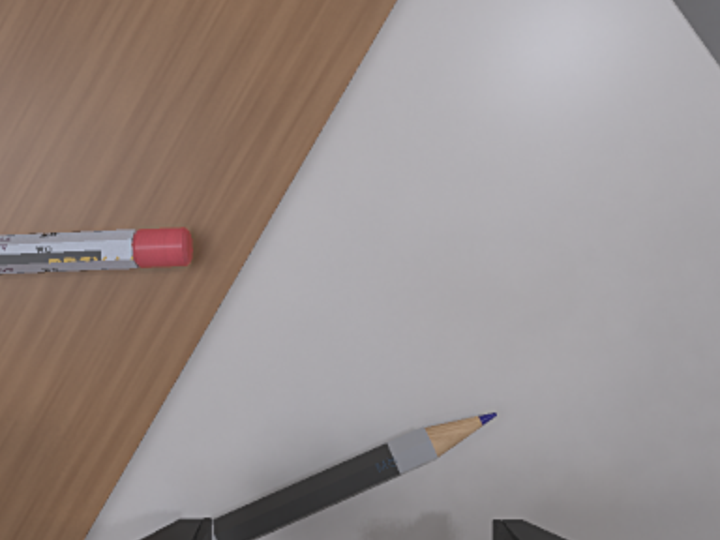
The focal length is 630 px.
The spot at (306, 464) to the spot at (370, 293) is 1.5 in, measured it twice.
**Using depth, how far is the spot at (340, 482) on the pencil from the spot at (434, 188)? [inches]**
2.4

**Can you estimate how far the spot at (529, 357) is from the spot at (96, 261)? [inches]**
3.5

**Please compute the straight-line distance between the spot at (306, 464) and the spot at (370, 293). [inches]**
1.5

